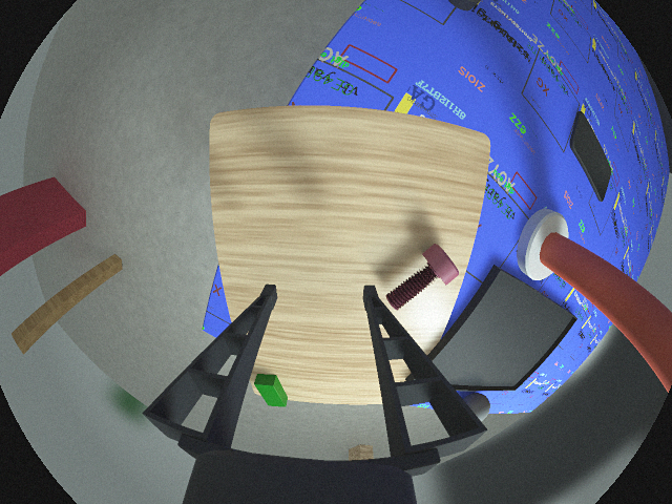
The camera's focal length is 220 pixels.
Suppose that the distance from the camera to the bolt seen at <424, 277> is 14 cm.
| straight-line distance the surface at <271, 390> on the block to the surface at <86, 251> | 163.3 cm |
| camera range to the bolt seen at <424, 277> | 14 cm |
